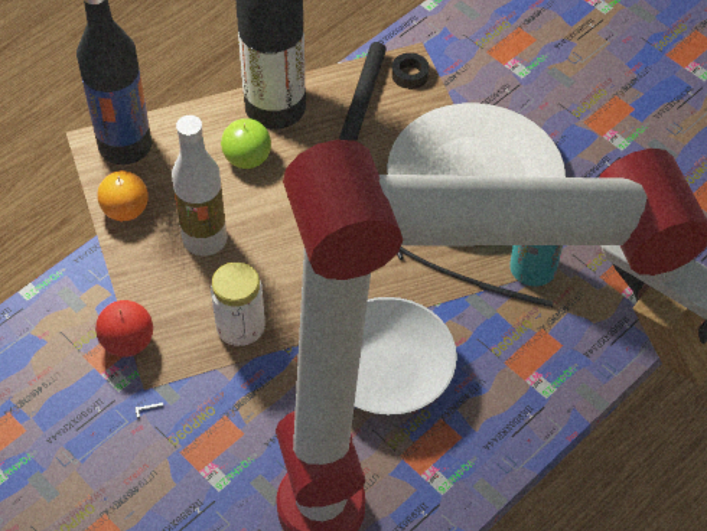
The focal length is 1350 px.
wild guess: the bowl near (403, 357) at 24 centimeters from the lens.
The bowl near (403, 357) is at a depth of 170.7 centimeters.
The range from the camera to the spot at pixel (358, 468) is 144.4 centimeters.
